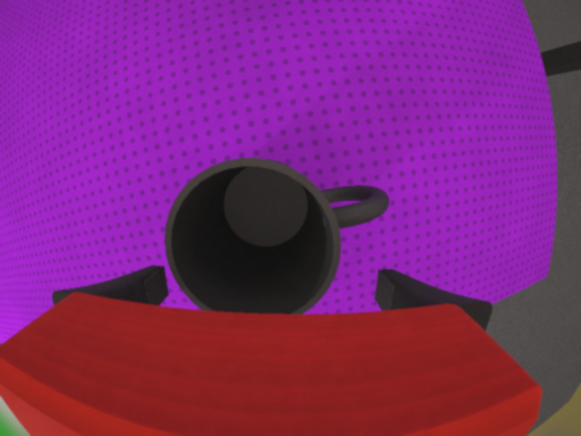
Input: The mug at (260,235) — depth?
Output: That's 20.3 cm.
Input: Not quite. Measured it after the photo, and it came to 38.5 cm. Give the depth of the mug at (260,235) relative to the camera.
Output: Depth: 38.5 cm.
